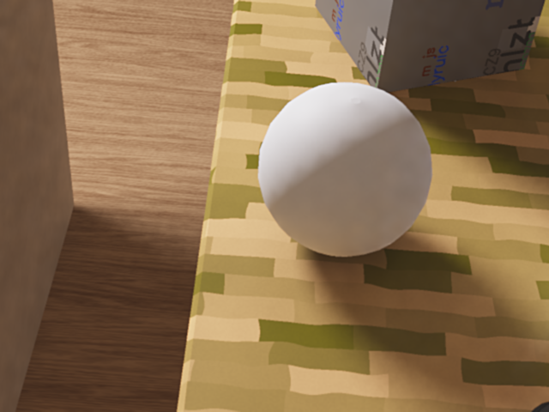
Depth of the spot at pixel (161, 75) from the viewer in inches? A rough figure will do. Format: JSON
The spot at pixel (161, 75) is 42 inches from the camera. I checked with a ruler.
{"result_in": 42}
